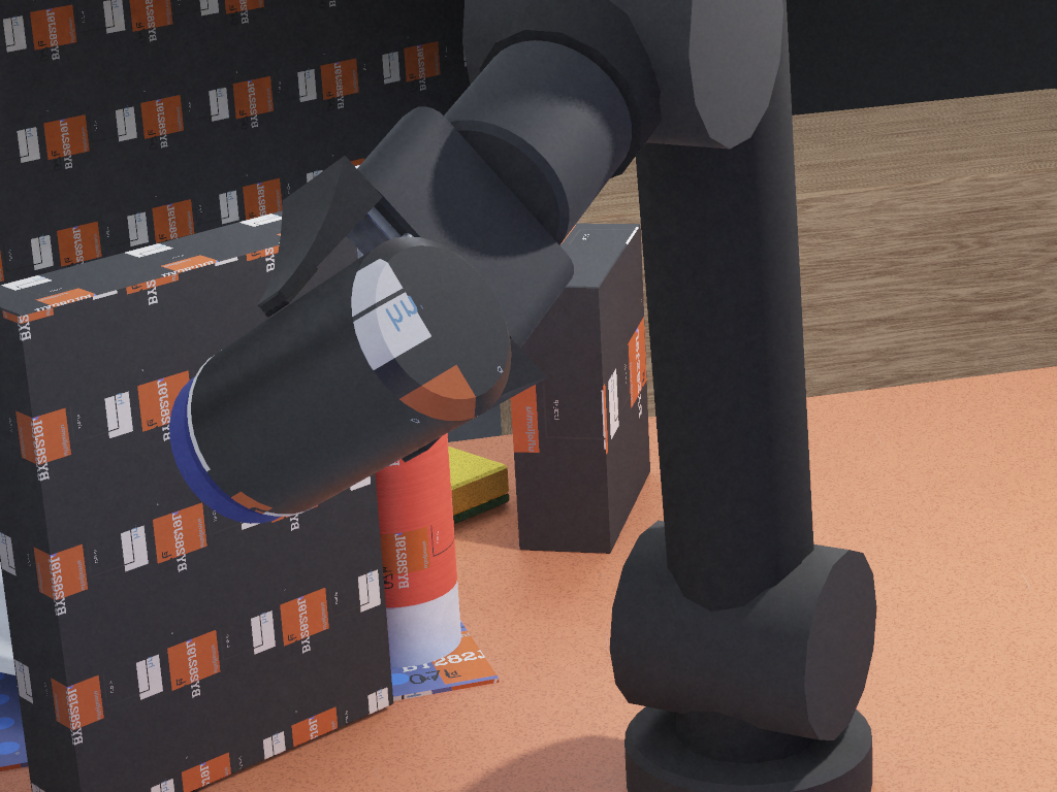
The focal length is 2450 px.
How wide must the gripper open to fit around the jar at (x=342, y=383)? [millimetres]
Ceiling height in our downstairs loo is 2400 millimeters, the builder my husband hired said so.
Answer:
69 millimeters
